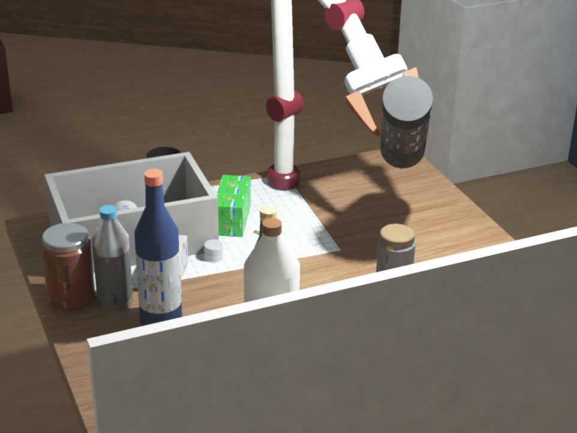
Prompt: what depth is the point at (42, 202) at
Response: It's 3.9 metres away.

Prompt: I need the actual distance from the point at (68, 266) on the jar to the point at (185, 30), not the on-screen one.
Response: The distance is about 3.2 metres.

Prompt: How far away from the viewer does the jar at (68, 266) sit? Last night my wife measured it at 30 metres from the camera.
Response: About 2 metres, going by the photo. Is 30 metres a typo?

